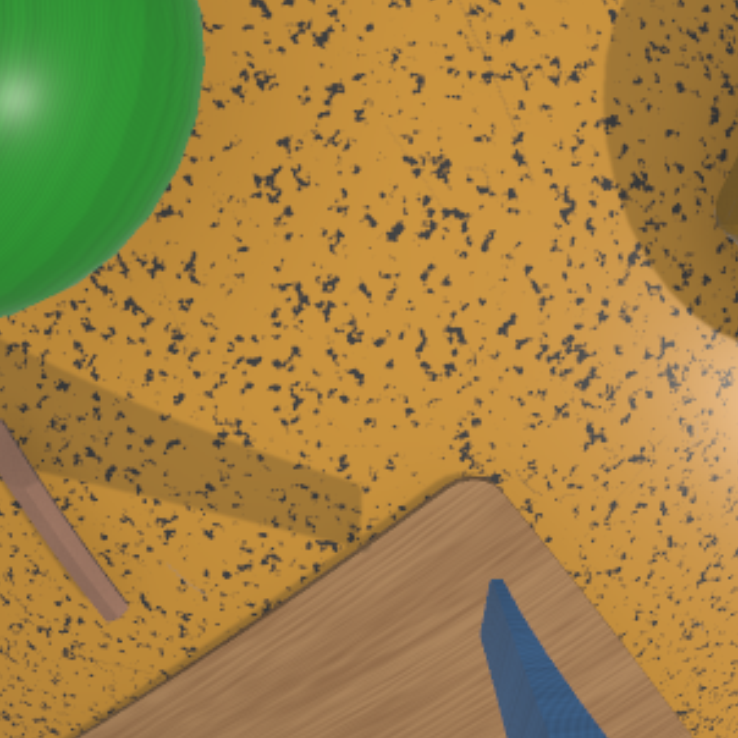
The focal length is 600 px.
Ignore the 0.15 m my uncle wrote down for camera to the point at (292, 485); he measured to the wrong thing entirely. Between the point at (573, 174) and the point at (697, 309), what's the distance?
~0.04 m.
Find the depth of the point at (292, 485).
~0.123 m.
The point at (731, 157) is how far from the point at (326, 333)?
~0.093 m.
